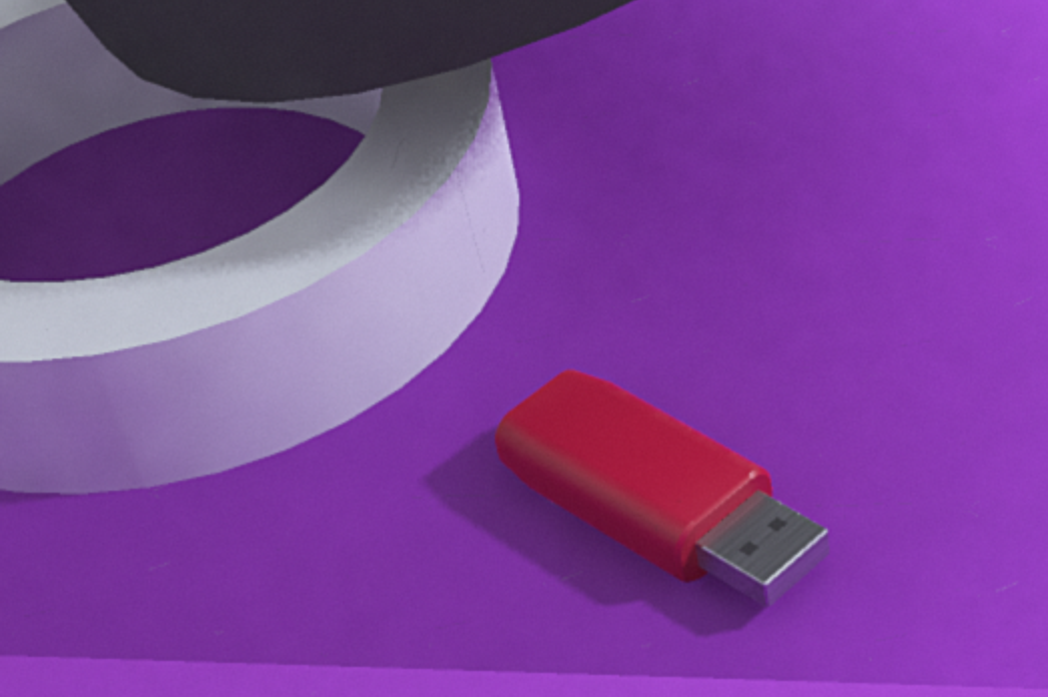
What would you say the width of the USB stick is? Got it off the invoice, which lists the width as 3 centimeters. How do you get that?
Actual span = 3.0 cm (as stated)
There's nothing to calculate: the width is 3.0 cm.
